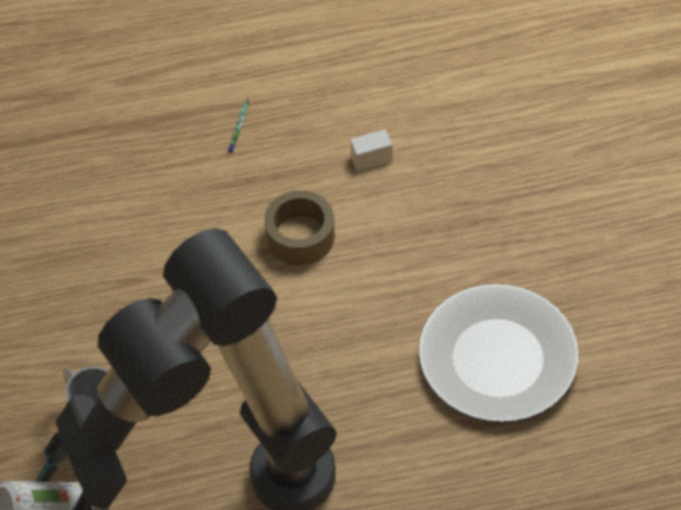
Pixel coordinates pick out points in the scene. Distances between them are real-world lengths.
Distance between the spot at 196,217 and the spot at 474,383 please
Approx. 0.51 metres.
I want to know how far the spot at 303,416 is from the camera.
Approx. 2.19 metres.
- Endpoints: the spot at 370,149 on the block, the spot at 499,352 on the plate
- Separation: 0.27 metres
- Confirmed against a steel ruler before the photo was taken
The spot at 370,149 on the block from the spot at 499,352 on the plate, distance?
0.27 metres.
